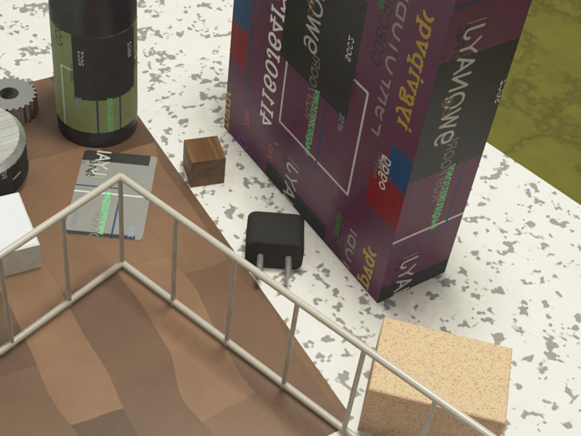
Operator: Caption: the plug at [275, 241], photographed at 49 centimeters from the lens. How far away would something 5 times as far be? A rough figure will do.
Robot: 245 centimeters.
